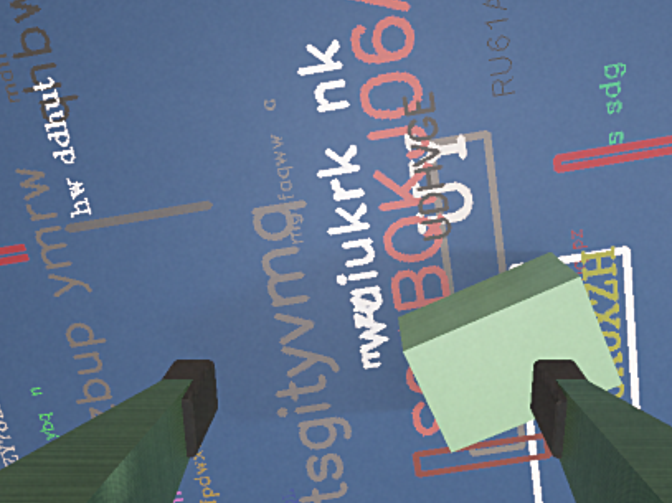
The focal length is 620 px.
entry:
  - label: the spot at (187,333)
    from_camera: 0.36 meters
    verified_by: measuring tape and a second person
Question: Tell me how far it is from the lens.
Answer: 0.36 meters.

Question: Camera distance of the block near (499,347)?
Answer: Approx. 0.302 meters.

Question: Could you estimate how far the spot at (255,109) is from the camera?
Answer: Approx. 0.328 meters.

